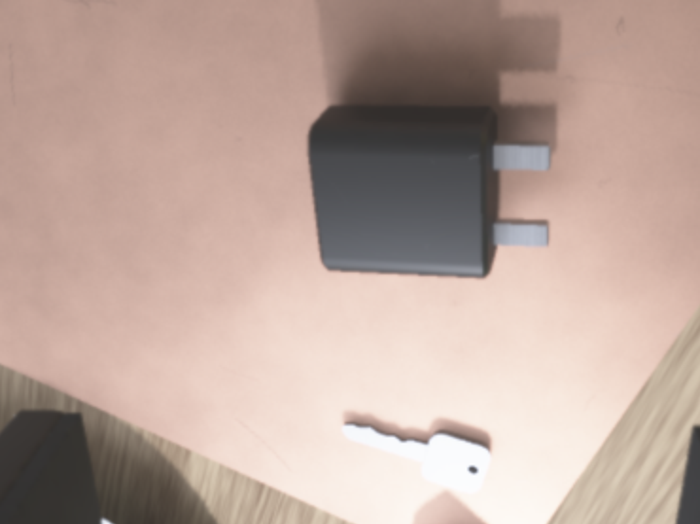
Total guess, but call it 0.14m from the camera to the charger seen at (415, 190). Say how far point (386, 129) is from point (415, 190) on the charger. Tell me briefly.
roughly 0.017m

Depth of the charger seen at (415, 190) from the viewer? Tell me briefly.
0.22m or so.

